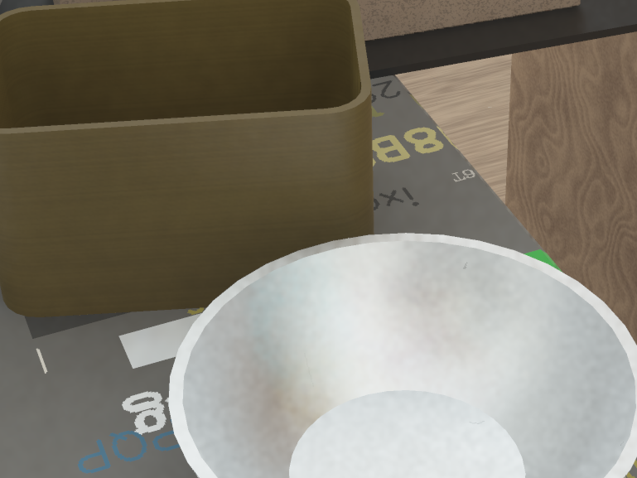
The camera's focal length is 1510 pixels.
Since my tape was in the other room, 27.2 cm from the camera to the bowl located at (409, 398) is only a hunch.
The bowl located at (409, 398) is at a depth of 35.5 cm.
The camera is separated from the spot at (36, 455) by 35 cm.
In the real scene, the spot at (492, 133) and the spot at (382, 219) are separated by 111.3 cm, point to point.
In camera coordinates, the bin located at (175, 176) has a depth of 36.4 cm.
